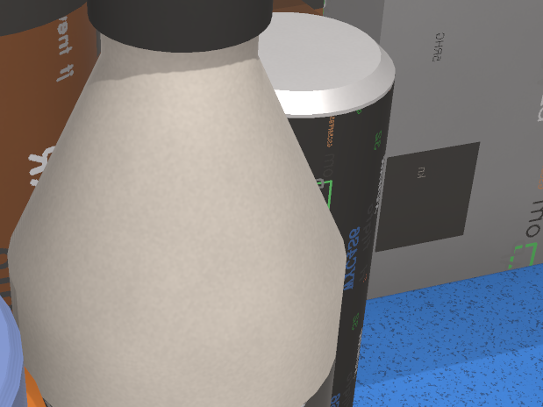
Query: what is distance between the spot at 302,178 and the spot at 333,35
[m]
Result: Close to 0.111 meters.
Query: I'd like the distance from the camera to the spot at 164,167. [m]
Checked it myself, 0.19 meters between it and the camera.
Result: No need to estimate: it's 0.19 meters.
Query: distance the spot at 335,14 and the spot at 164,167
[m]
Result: It comes to 0.229 meters.
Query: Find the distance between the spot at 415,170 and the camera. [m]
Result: The depth is 0.415 meters.
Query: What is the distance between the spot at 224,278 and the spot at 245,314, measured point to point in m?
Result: I get 0.008 meters.
